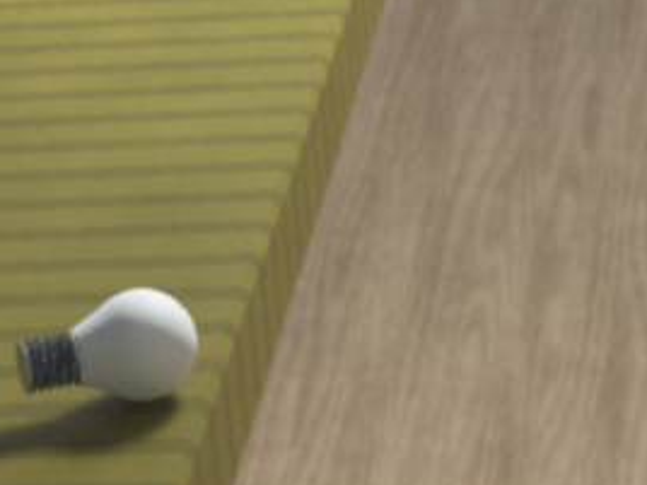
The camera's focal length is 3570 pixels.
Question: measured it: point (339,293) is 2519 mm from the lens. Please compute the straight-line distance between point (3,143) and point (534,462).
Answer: 1447 mm

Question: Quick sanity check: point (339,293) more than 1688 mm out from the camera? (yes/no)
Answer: Yes

